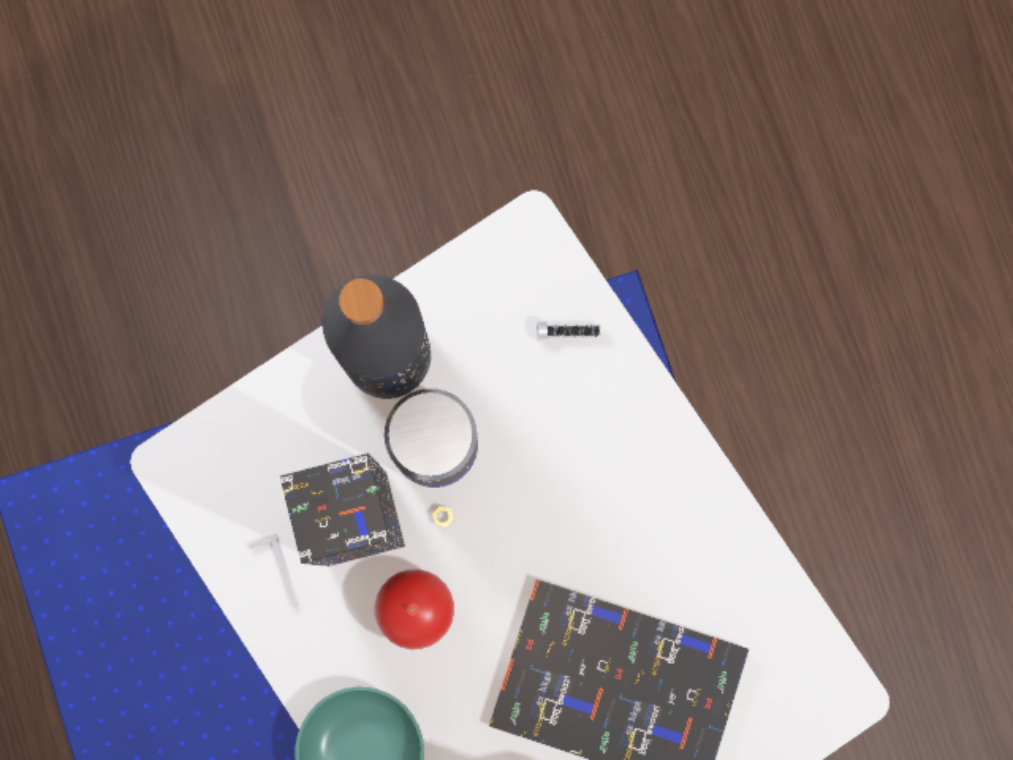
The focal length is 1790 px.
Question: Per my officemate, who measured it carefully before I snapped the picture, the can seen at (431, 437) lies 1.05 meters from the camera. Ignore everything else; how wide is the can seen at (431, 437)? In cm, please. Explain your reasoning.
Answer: Distance = 105.0 cm (your figure)
Endpoints: (398, 402), (466, 471)
Apparent size = √((466 - 398)² + (471 - 402)²) = 97 px
Real size = distance × apparent size / focal length = 105.0 × 97 / 1790 = 5.7 cm
